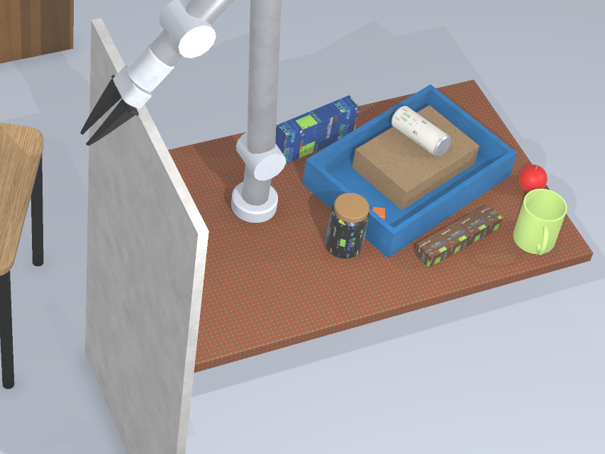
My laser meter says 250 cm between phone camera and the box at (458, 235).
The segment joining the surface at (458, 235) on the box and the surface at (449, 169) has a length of 14 cm.
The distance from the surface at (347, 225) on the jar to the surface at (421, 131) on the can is 25 cm.
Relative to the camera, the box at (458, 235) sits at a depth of 250 cm.
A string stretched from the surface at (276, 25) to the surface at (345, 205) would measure 34 cm.
